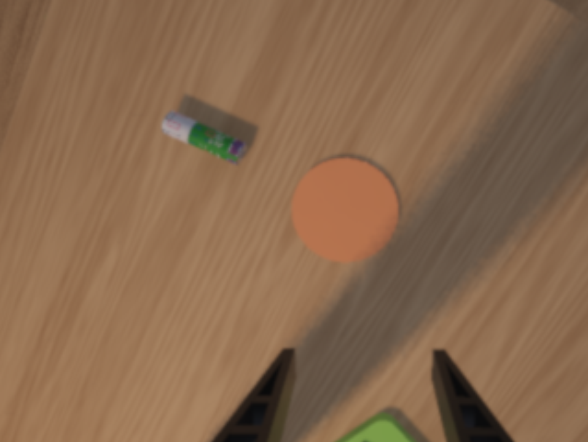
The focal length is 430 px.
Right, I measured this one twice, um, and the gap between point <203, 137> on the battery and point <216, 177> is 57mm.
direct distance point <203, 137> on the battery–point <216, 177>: 57mm.
